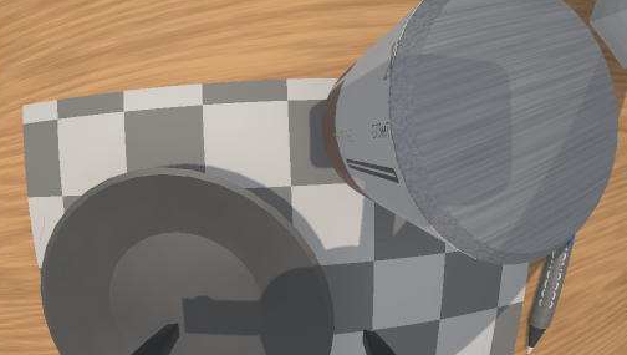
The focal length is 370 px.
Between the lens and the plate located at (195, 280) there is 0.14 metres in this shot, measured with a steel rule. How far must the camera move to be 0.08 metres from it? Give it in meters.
0.06 metres
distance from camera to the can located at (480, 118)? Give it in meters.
0.06 metres
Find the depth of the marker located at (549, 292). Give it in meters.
0.15 metres
